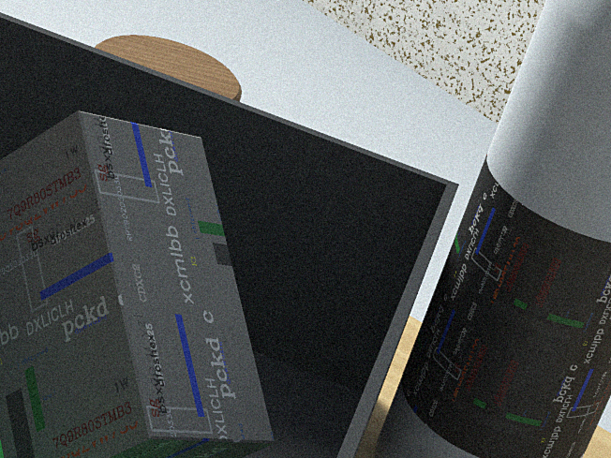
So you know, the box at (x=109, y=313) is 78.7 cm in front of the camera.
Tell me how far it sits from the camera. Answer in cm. 78.7 cm
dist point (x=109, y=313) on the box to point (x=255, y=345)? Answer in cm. about 29.3 cm
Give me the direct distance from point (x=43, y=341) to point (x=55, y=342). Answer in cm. about 0.8 cm
